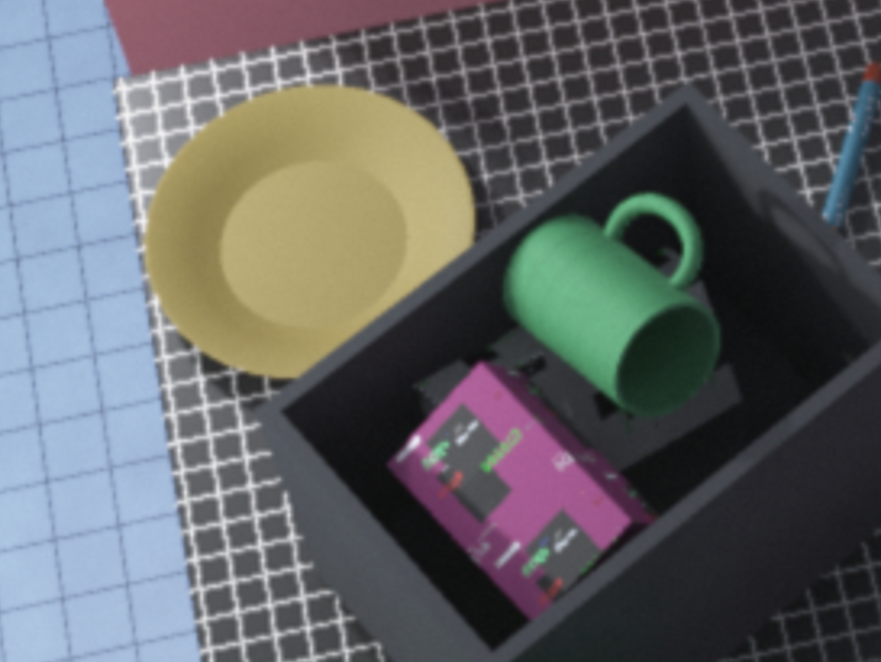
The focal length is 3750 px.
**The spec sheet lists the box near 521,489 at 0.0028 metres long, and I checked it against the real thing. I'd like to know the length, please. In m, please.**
About 0.12 metres, going by the photo. Is 0.0028 metres a typo?

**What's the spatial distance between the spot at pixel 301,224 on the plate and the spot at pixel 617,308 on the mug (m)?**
Roughly 0.37 metres

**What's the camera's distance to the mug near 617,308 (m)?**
Roughly 1.98 metres

